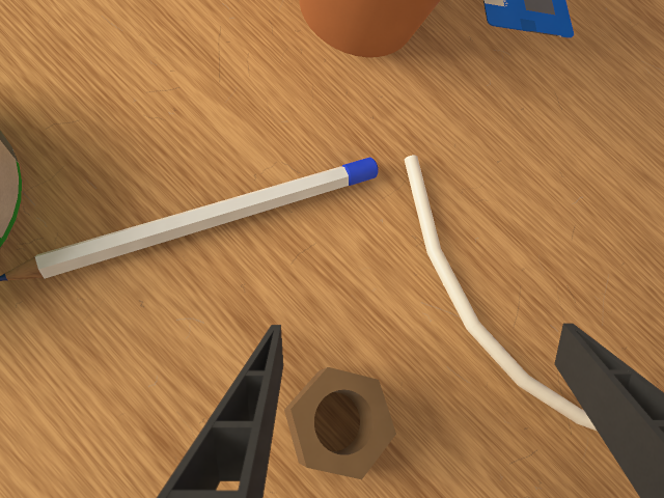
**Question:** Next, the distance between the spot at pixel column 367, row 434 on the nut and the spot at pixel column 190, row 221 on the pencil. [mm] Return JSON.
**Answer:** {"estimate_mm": 99}

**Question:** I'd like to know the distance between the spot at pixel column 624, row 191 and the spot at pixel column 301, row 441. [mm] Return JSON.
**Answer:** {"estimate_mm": 202}

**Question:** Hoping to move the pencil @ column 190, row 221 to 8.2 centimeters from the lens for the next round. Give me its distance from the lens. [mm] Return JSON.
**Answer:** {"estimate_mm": 178}

